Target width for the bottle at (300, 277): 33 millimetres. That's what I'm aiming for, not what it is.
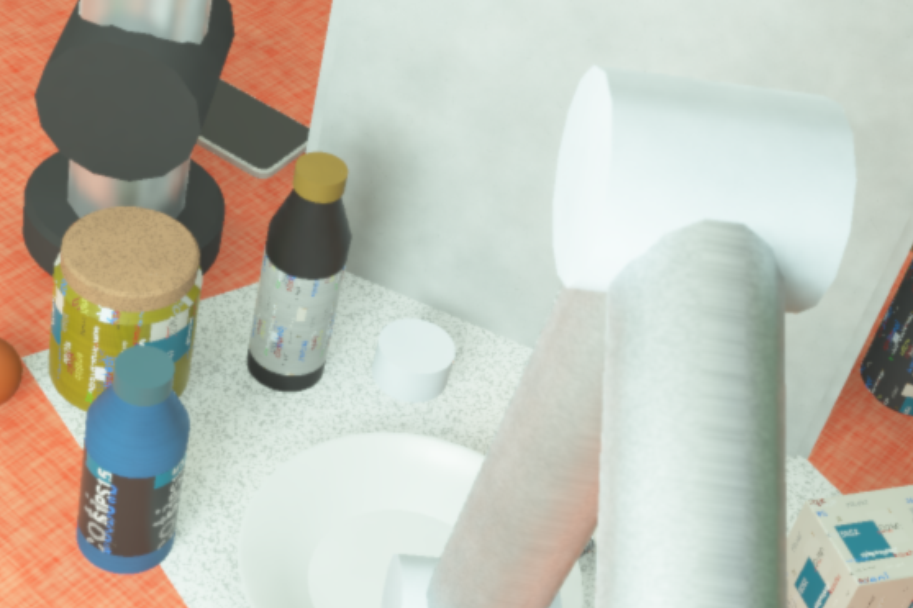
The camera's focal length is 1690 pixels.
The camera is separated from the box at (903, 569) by 908 millimetres.
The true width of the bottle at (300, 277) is 46 millimetres.
